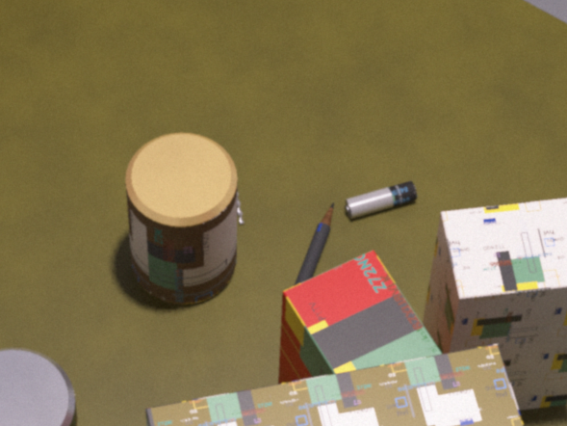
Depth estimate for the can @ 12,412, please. About 135 centimetres.
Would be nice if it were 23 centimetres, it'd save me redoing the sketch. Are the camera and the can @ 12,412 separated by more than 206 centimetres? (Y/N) N
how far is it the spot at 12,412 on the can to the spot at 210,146 I get 22 centimetres.
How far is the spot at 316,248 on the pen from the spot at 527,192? ~16 centimetres
